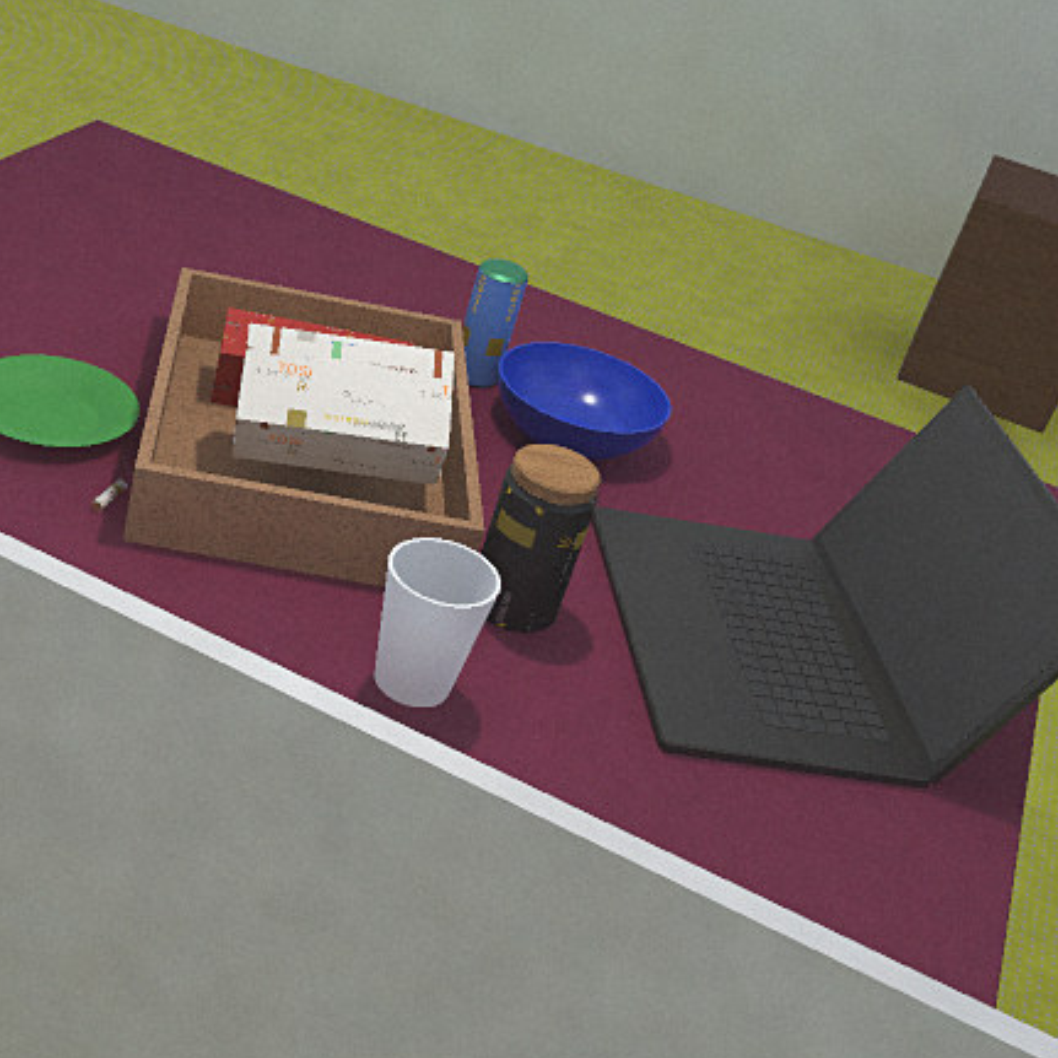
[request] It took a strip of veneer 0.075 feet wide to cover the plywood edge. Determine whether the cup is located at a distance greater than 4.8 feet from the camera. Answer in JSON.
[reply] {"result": false}
